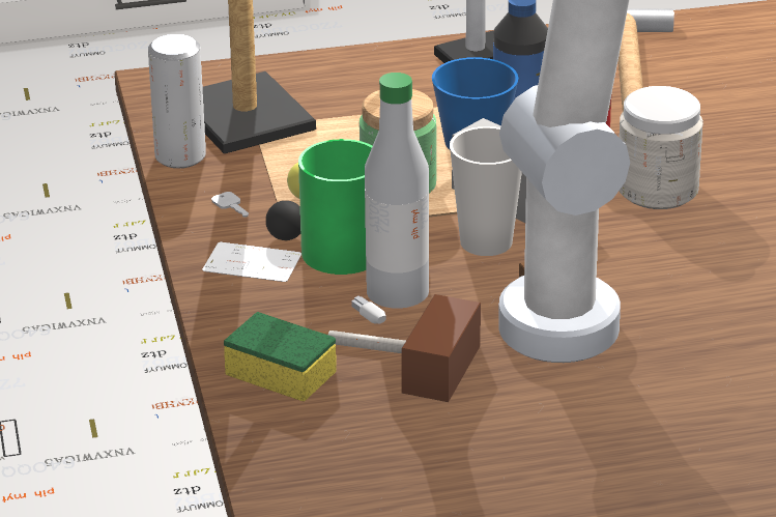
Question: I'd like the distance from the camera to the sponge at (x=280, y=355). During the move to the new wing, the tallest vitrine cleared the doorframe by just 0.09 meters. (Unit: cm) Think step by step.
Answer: True size ≈ 6.4 cm
Edges: (269, 389), (290, 324)
Size in the image = √((290 - 269)² + (389 - 324)²) = 68 px
Focal length ≈ 2530 px
Depth = focal length × true size / size in the image = 2530 × 6.4 / 68 = 238.1 cm
